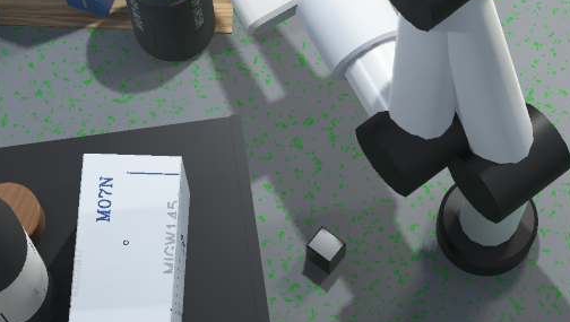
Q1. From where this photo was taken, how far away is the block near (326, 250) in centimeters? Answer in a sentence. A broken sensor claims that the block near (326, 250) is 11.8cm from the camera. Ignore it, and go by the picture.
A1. Seen from the camera, the block near (326, 250) lies at a depth of 127.9cm.

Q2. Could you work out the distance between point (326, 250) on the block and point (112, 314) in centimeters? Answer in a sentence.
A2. The vector from point (326, 250) on the block to point (112, 314) has a length of 36.5cm.

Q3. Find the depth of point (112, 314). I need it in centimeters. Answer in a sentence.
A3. Point (112, 314) sits 94.2cm from the camera.

